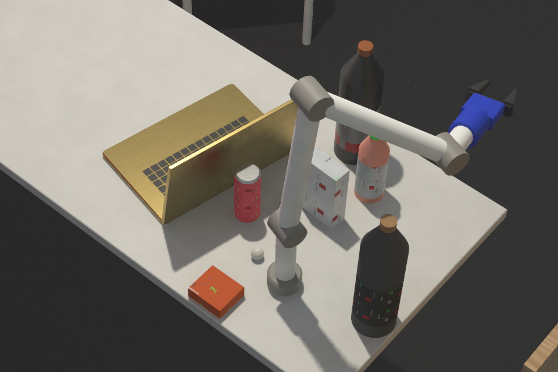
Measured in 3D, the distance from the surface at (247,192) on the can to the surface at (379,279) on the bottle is 0.4 meters.
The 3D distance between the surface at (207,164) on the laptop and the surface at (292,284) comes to 0.3 meters.
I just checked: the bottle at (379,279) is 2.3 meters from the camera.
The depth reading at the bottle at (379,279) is 2.3 meters.
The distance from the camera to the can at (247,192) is 2.5 meters.
